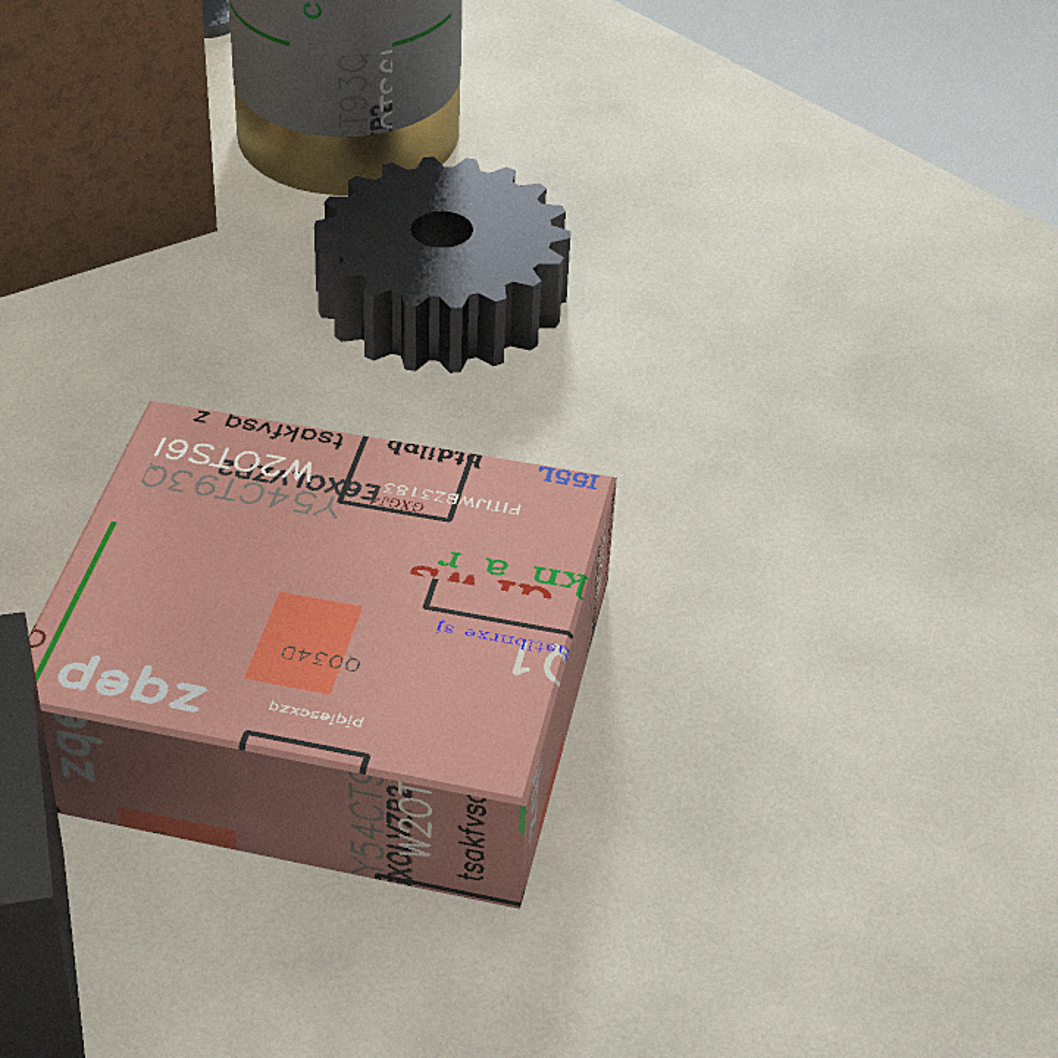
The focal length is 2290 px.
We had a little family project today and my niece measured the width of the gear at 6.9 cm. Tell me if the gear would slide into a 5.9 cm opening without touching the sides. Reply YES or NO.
NO

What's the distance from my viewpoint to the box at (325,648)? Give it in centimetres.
50.1 cm from the camera.

